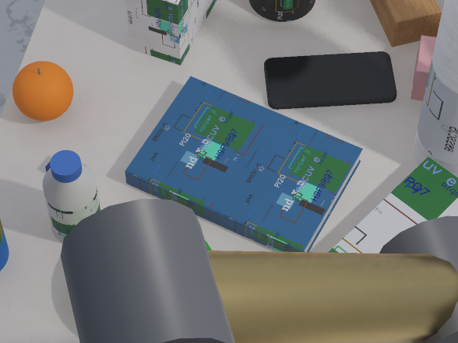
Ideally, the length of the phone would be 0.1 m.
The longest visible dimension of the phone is 0.14 m.
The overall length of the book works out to 0.21 m.
